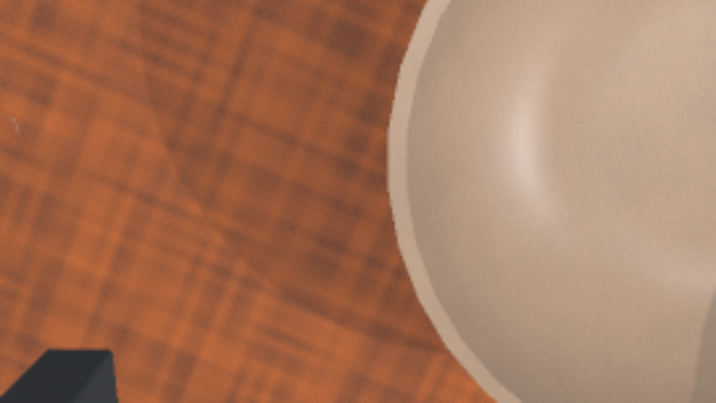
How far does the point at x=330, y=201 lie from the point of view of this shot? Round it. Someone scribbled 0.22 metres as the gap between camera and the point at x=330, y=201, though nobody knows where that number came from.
I'd say 0.25 metres.

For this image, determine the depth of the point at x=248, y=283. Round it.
The depth is 0.26 metres.

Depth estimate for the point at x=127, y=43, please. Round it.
Its depth is about 0.24 metres.

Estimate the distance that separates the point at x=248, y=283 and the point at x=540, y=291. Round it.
Just about 0.06 metres.

